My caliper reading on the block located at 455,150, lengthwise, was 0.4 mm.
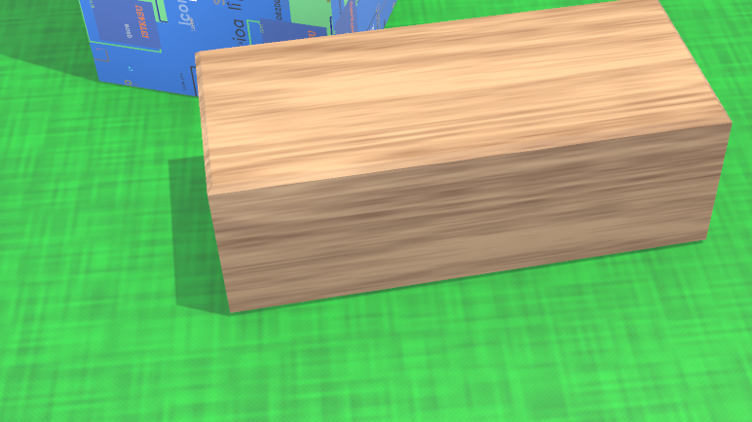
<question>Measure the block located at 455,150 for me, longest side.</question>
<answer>It looks closer to 121 mm, so I'd double-check that 0.4 mm.</answer>
